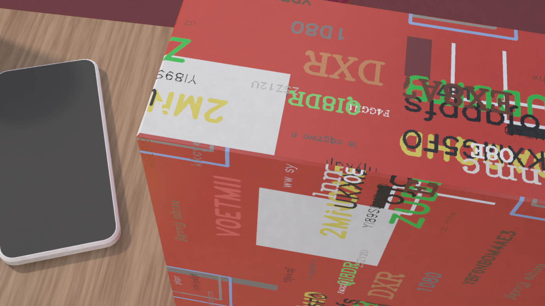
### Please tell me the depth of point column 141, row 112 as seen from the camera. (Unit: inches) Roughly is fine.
18 inches

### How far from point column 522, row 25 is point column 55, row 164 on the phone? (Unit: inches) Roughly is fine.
49 inches

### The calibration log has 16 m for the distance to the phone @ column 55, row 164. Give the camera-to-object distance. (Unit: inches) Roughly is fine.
I think there's been a mix-up: it looks like 16 inches, not 16 m.

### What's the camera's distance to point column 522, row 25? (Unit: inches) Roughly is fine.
56 inches

